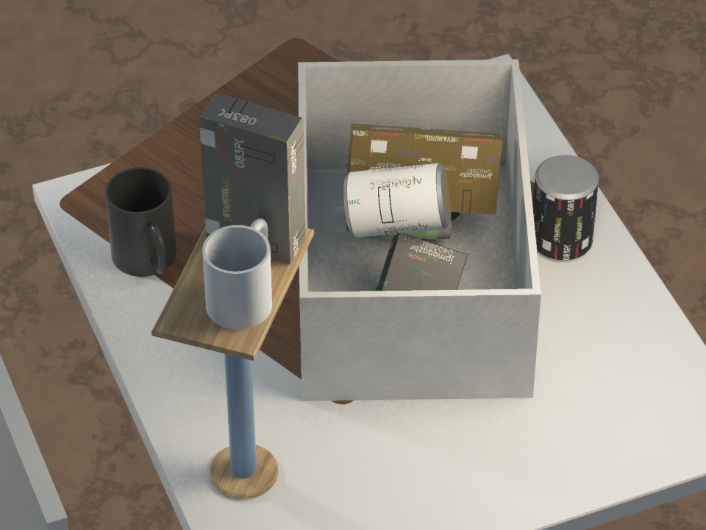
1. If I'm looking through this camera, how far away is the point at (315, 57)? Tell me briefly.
About 3.24 m from the camera.
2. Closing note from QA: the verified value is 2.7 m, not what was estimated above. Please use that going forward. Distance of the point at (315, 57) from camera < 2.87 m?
yep
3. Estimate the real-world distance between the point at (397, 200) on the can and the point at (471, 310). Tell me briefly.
Straight line: 0.13 m.
